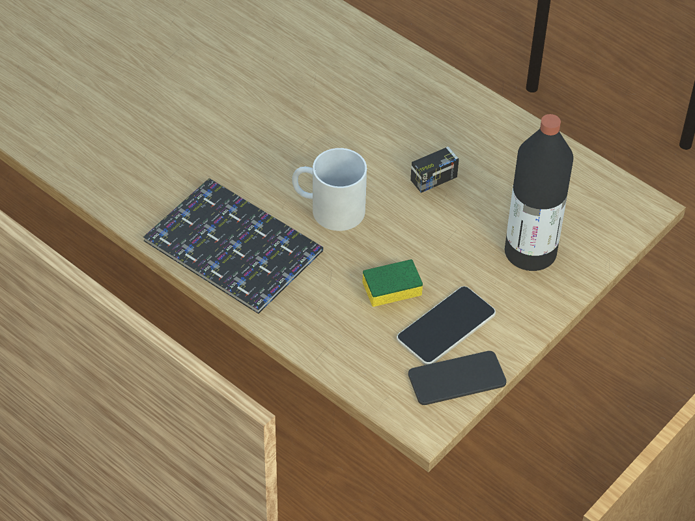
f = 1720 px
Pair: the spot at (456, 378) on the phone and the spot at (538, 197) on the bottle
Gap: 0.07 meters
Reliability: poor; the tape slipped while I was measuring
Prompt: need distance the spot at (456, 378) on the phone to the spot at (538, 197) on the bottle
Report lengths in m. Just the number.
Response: 0.31

